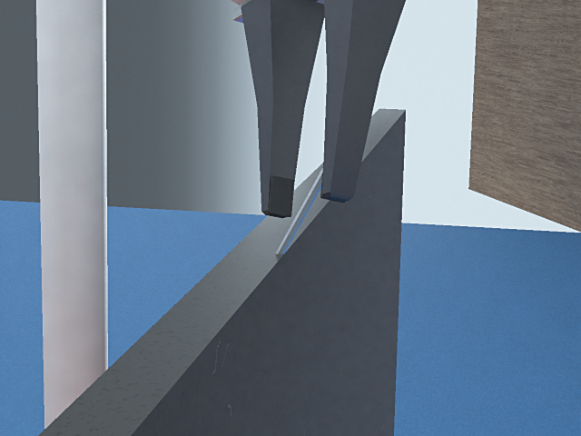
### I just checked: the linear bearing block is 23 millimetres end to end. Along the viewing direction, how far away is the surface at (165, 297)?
4006 millimetres.

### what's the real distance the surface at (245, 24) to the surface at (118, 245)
4312 millimetres.

